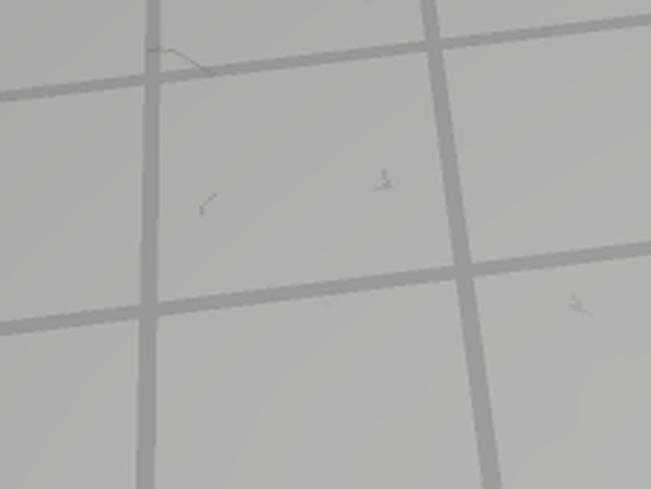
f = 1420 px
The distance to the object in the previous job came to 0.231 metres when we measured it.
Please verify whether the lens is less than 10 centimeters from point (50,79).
no
